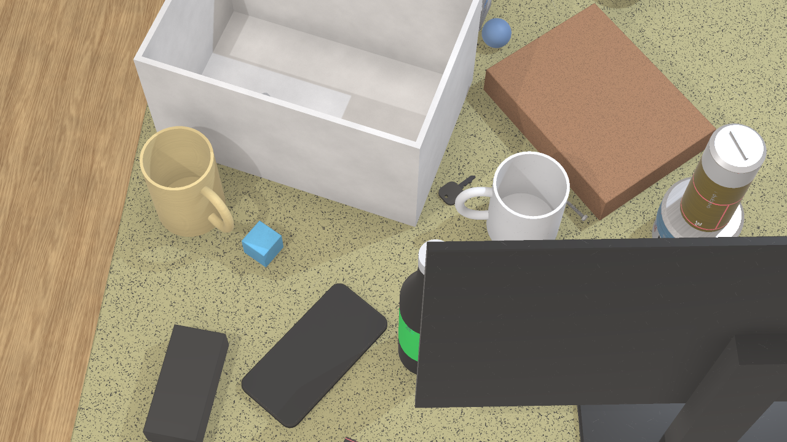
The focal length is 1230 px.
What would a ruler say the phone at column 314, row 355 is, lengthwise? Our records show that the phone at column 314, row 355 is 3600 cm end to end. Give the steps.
3600 cm can't be right, so I'll go by the picture.
Depth ≈ 124.8 cm
Opposite edges: (264, 408), (364, 300)
Apparent size = √((364 - 264)² + (408 - 300)²) = 147 px
True size = depth × apparent size / focal length = 124.8 × 147 / 1230 = 14.9 cm
